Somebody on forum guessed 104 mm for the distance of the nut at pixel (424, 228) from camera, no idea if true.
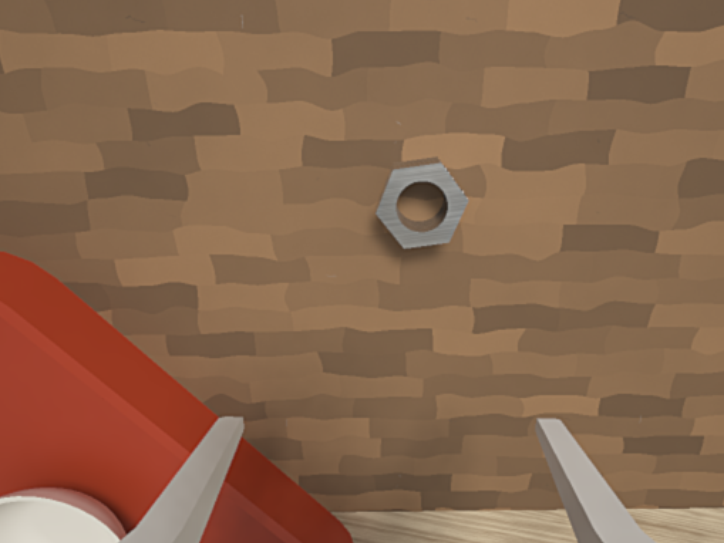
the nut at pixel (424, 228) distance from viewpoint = 205 mm
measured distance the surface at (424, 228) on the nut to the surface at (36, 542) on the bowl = 280 mm
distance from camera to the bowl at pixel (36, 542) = 285 mm
